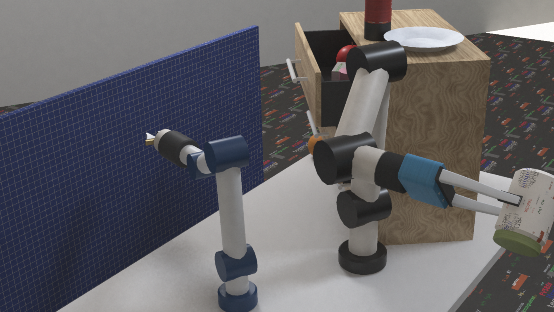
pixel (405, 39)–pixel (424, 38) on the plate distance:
0.043 metres
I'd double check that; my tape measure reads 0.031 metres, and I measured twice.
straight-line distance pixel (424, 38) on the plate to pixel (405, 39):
0.031 metres
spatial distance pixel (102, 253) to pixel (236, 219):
0.512 metres
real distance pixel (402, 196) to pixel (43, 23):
2.732 metres
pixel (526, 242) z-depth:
0.771 metres
